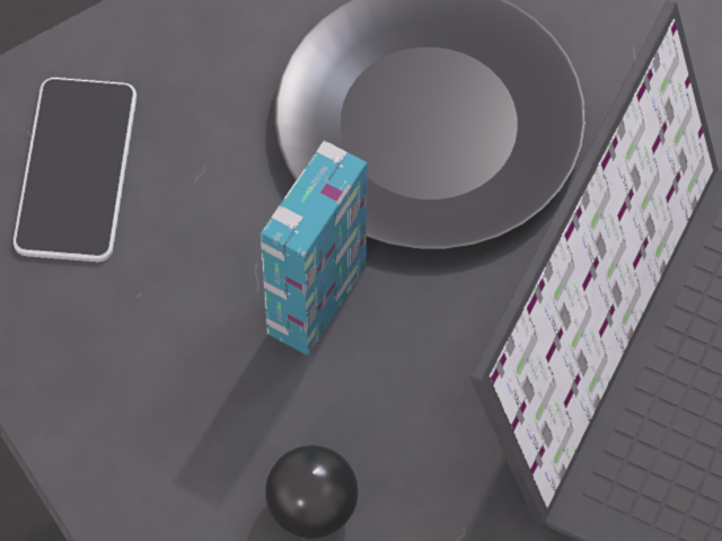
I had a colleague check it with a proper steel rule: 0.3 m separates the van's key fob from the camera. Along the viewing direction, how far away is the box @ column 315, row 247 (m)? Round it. 1.6 m
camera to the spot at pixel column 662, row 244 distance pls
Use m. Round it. 1.7 m
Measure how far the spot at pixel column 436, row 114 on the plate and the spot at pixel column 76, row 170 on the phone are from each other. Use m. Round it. 0.3 m
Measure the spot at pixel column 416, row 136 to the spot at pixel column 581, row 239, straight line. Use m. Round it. 0.3 m
